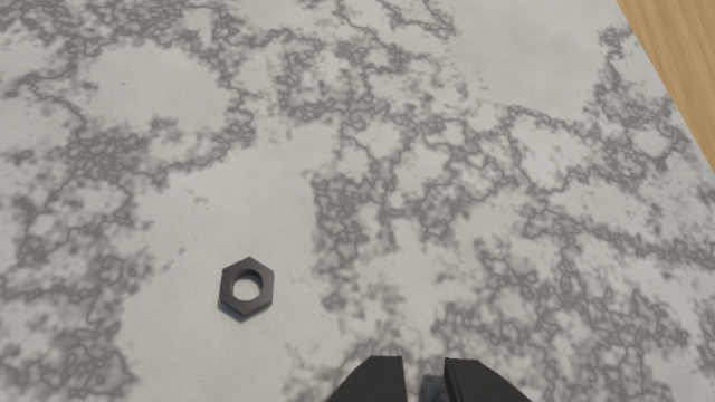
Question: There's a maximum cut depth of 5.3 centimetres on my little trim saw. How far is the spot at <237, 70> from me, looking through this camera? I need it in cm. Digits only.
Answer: 18.1

